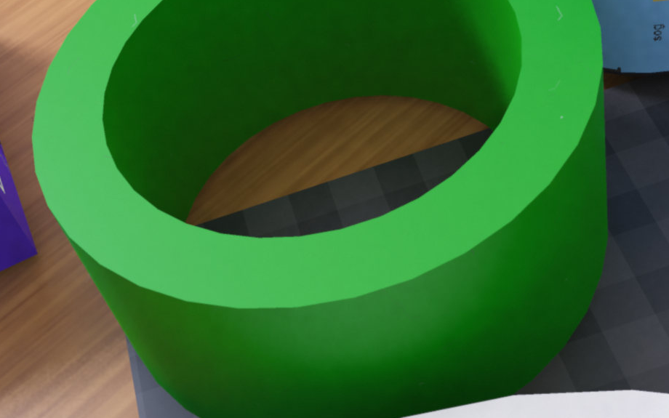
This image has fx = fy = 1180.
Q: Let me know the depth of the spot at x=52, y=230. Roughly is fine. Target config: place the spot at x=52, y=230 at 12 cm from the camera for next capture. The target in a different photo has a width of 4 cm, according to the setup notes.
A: Around 26 cm.
